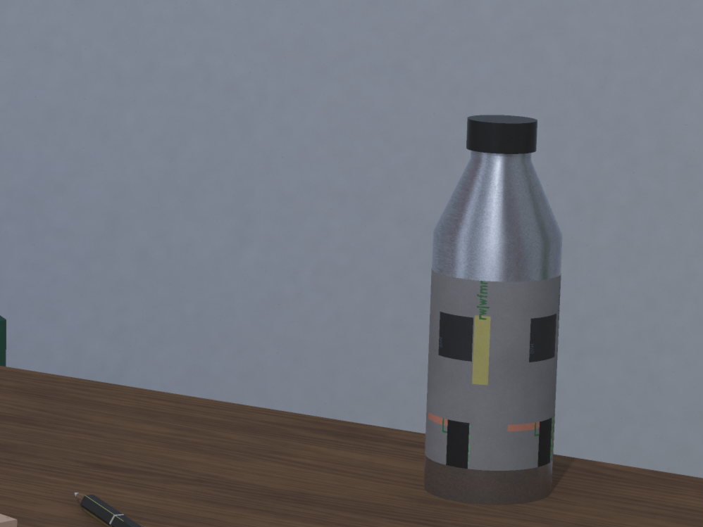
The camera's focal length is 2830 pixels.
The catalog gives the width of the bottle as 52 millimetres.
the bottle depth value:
1136 millimetres.
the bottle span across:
52 millimetres.
